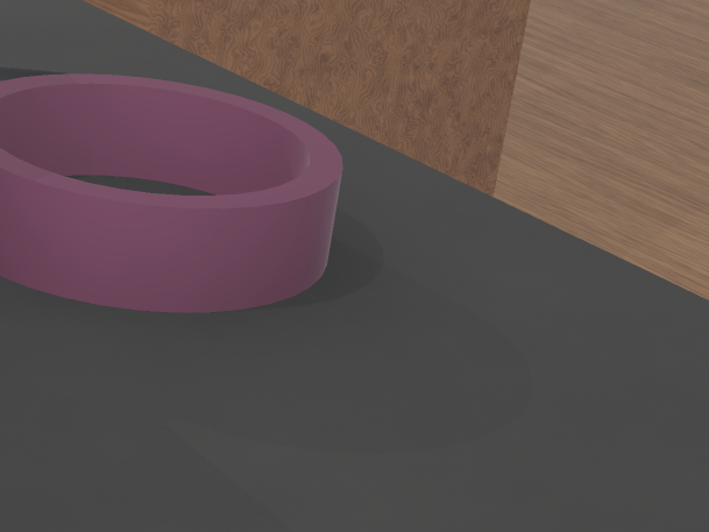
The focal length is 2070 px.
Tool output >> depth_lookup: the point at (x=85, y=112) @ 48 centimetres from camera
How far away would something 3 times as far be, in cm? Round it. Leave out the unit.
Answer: 144
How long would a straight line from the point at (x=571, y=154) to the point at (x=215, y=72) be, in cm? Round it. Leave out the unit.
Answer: 219
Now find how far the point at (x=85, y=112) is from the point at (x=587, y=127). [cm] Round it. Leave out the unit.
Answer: 242
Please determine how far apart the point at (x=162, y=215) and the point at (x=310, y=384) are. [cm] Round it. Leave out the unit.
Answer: 5
